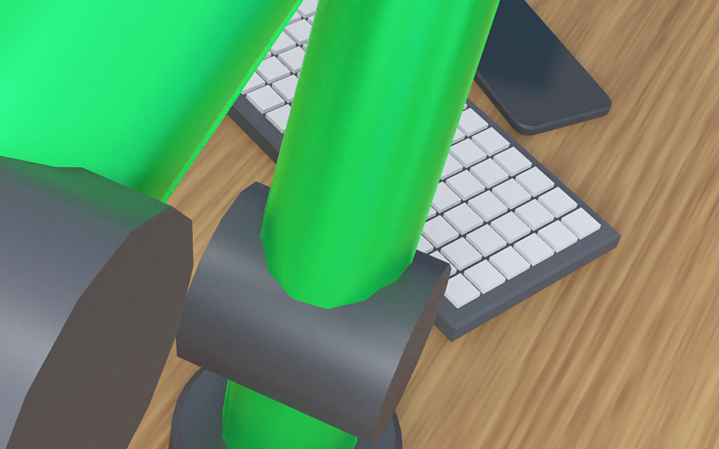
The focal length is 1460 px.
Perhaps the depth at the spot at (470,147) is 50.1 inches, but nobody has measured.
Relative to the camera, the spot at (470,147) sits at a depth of 33.5 inches.
